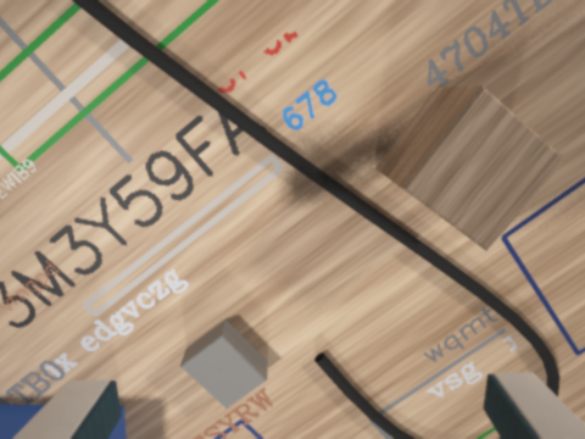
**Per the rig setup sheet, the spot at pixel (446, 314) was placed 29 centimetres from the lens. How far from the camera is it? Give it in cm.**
29 centimetres

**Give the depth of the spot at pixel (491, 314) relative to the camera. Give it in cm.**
29.2 centimetres

